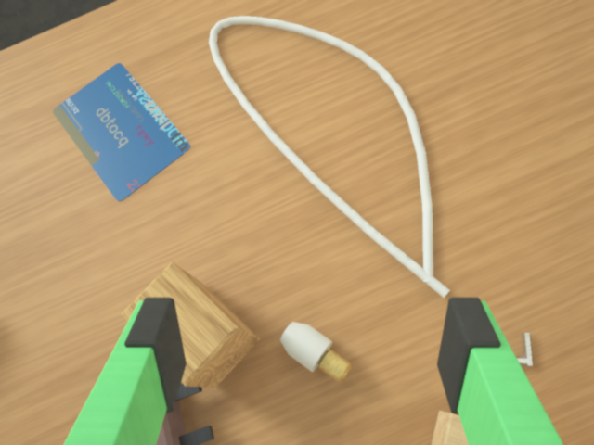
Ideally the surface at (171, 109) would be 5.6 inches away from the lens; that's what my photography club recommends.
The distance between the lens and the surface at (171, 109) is 11.8 inches.
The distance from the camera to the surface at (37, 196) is 11.5 inches.
